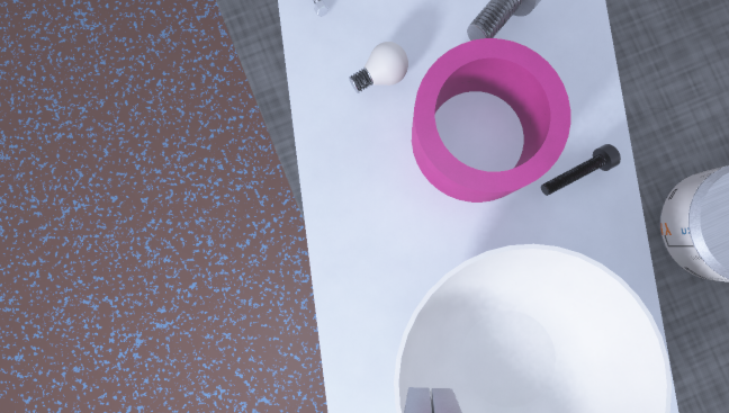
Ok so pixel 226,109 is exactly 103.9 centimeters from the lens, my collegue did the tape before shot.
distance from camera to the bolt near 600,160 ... 22 centimeters.
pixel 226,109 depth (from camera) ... 103.9 centimeters.
